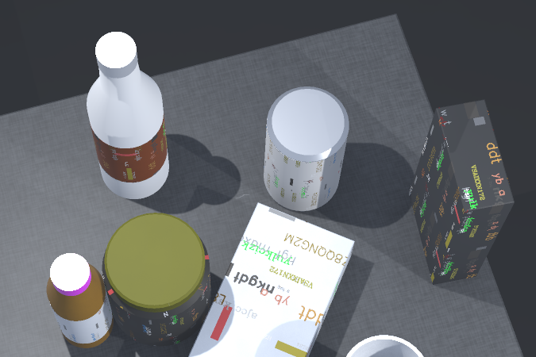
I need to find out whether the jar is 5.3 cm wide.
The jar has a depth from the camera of 112.6 cm.
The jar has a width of 8.3 cm.
